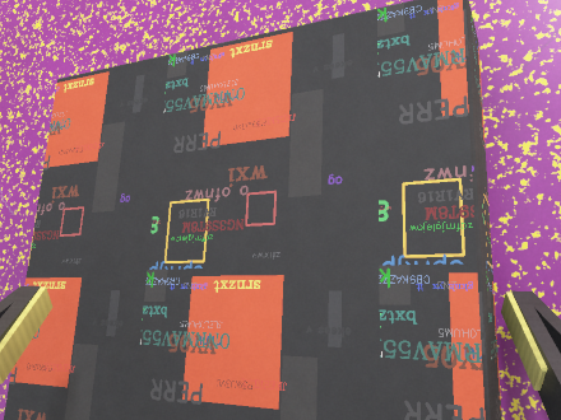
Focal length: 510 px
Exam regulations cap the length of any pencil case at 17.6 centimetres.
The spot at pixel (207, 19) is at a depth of 17.7 centimetres.
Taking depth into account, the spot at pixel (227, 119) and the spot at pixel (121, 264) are 4.7 centimetres apart.
